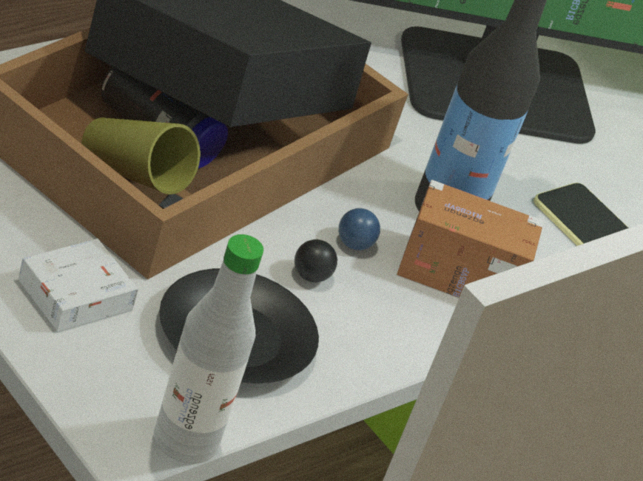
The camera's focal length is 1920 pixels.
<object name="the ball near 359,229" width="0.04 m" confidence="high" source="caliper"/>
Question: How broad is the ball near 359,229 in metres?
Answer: 0.04 m, as you mentioned.

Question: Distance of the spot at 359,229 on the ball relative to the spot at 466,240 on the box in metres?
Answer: I get 0.11 m.

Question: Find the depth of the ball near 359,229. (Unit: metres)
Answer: The camera is 1.85 m from the ball near 359,229.

